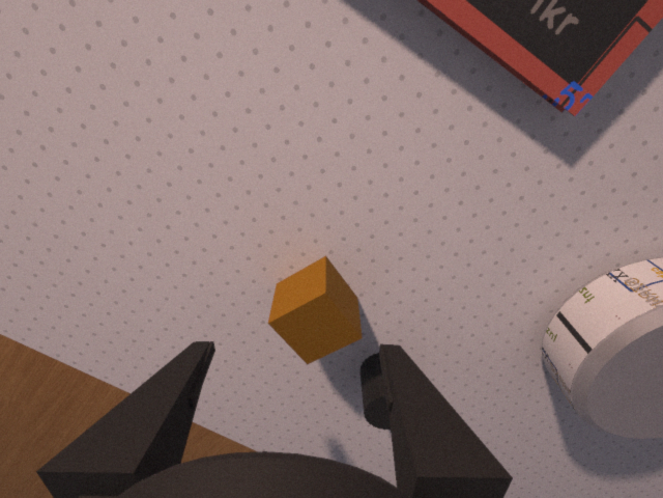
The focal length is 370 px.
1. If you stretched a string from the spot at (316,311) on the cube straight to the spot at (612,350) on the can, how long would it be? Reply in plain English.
Straight line: 11.8 centimetres.
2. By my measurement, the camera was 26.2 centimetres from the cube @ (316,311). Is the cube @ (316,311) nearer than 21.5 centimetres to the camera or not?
no
